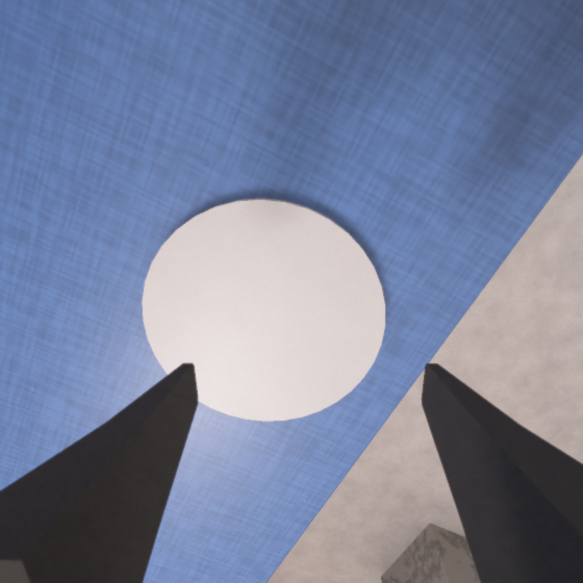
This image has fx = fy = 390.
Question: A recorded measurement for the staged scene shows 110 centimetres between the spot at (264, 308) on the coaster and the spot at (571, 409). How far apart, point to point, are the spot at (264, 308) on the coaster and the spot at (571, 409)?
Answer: 110 centimetres

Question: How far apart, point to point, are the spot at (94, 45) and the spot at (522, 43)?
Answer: ~13.6 centimetres

